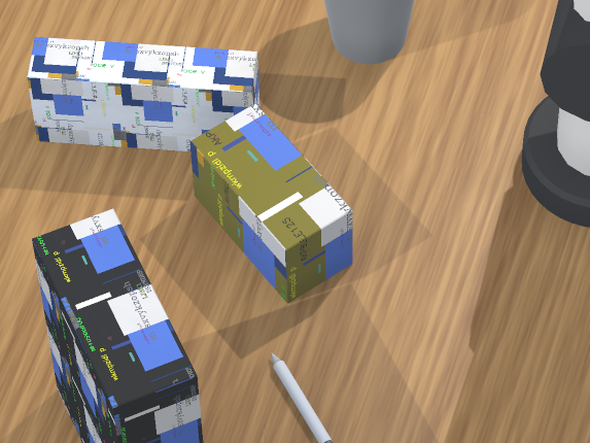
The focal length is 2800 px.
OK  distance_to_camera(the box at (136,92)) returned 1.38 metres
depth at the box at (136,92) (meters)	1.38
